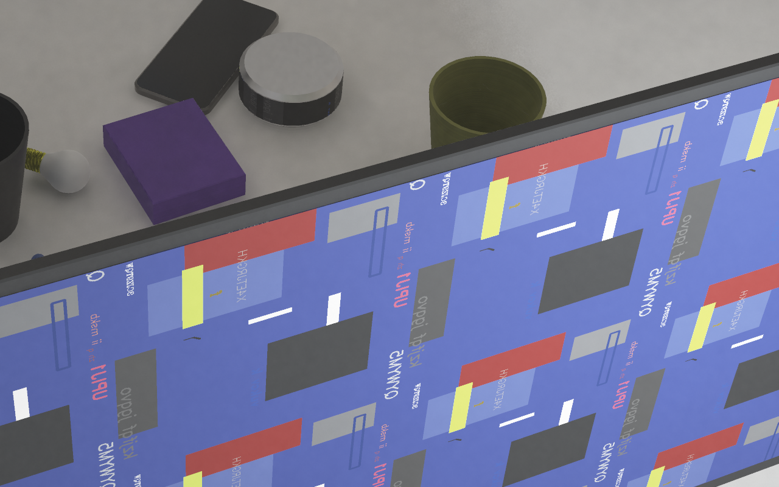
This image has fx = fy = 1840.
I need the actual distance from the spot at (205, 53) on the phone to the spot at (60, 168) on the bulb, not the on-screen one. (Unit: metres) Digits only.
0.19
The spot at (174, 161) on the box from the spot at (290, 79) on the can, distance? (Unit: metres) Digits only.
0.12
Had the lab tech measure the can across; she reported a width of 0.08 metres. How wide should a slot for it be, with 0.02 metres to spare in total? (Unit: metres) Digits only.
0.1
